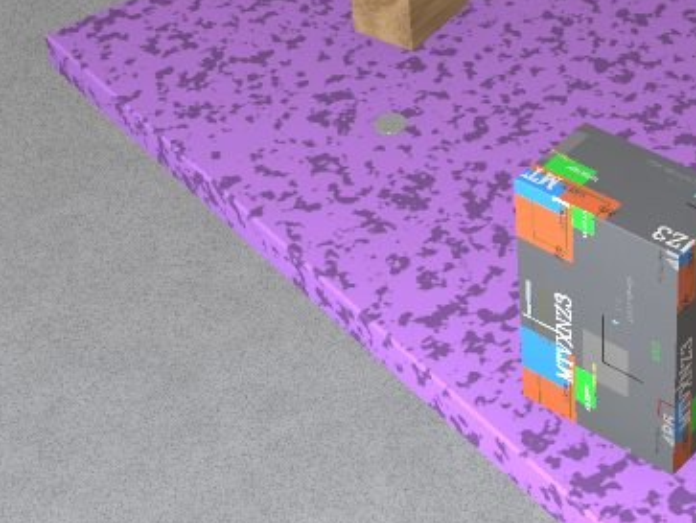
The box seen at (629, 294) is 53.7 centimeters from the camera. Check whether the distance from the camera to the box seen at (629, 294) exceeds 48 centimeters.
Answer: Yes.
